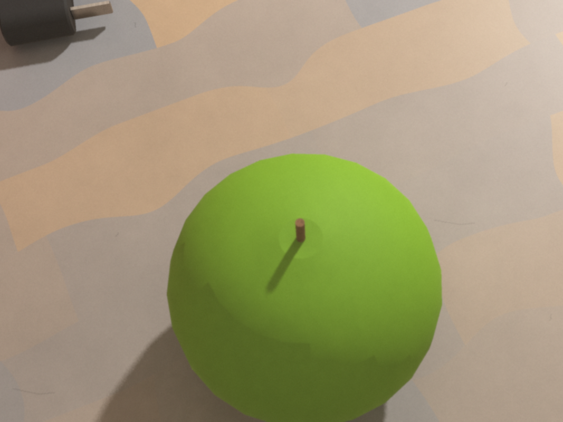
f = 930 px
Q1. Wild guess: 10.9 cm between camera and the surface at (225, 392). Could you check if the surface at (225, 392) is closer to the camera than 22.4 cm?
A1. no

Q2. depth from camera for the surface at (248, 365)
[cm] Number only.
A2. 25.3

